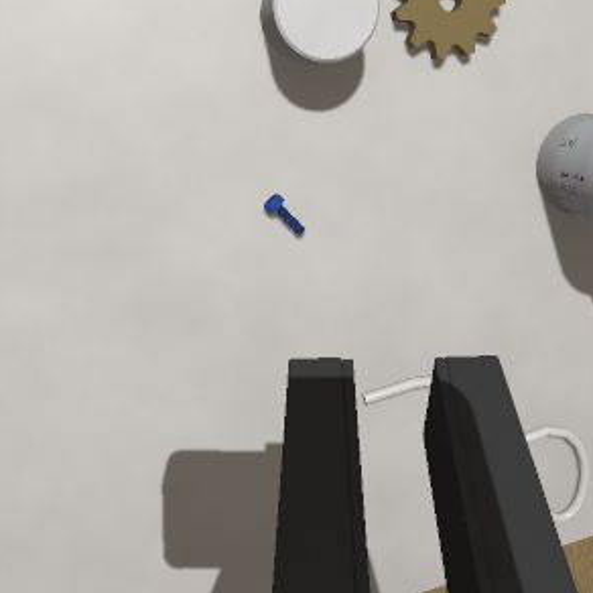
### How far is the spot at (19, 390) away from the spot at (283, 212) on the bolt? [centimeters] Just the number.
15.1

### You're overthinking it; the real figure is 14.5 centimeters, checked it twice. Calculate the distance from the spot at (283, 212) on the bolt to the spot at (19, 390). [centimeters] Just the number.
14.5

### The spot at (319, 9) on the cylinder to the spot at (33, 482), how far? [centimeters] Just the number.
25

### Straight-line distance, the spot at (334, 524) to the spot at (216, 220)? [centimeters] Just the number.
23.1

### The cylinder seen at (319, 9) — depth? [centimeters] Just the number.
25.7

